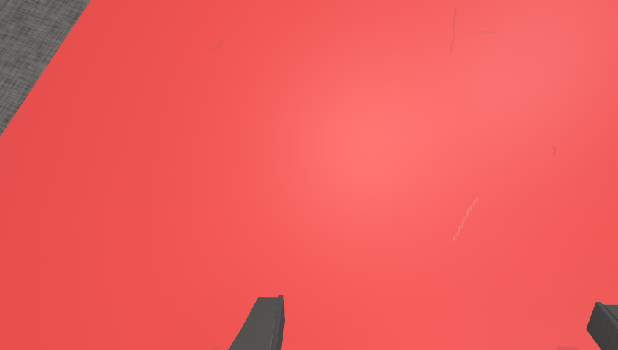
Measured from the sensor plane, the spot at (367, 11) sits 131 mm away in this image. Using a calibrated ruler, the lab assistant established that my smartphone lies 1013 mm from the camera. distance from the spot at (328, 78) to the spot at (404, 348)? 75 mm
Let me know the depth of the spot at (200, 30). 130 mm
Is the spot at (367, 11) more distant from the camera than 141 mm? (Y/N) N
